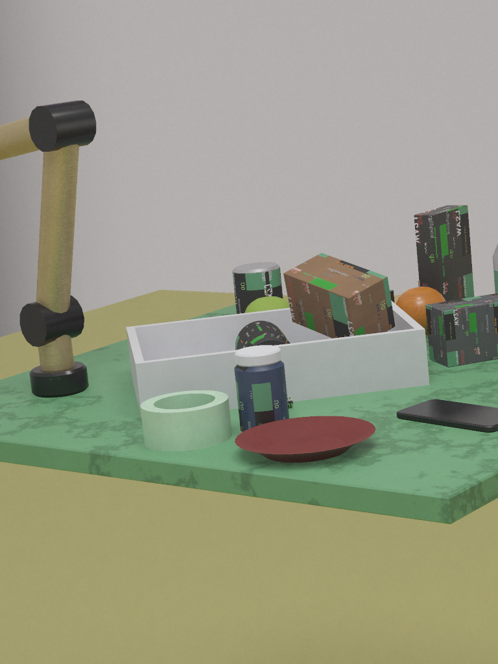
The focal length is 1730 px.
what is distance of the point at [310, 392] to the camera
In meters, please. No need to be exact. 2.3 m
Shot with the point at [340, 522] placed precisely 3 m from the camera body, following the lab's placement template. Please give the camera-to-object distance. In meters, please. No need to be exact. 3 m
